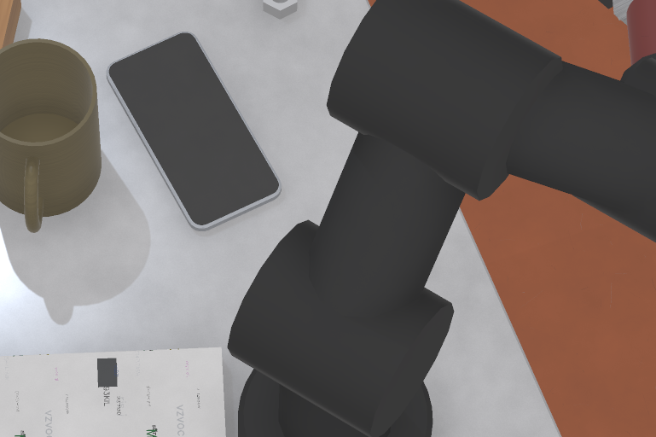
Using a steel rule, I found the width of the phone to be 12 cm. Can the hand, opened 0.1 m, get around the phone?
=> Nope.
